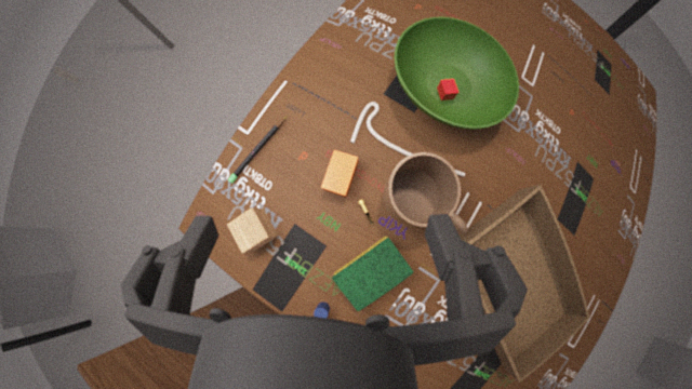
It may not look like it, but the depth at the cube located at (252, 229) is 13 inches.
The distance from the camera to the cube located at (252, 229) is 13 inches.
